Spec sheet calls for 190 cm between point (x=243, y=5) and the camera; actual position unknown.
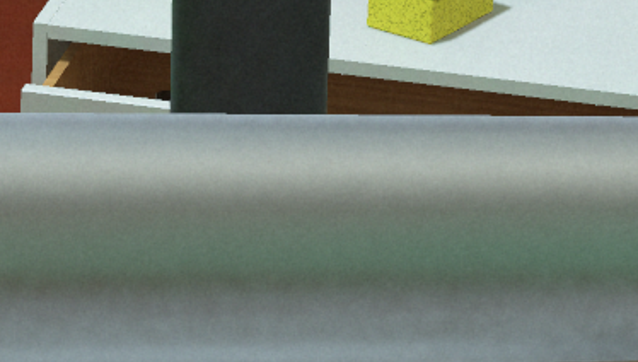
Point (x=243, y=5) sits 170 cm from the camera.
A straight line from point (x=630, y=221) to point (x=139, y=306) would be 16 cm long.
